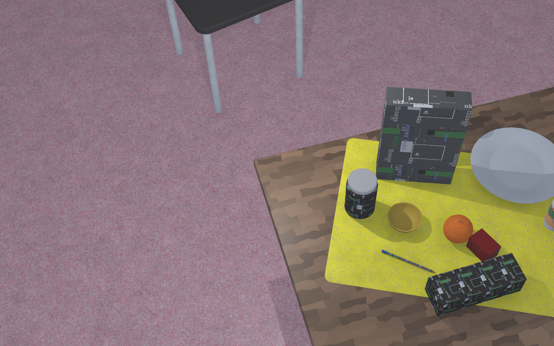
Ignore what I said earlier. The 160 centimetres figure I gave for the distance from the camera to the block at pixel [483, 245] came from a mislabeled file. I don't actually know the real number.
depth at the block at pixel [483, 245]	169 centimetres
